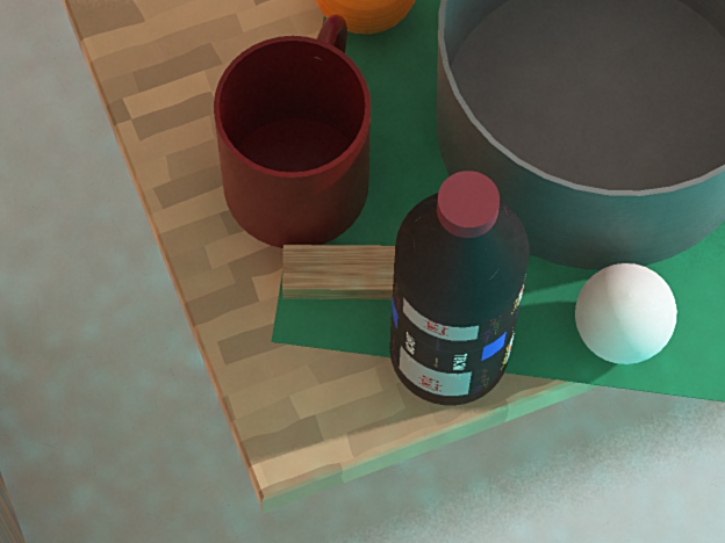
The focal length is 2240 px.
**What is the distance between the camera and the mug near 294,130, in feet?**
4.4ft.

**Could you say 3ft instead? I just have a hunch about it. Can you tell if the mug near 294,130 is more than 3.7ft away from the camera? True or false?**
True.

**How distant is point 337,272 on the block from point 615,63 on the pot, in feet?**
0.7ft.

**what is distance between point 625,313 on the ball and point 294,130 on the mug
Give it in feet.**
0.8ft.

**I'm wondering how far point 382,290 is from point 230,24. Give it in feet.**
0.7ft.

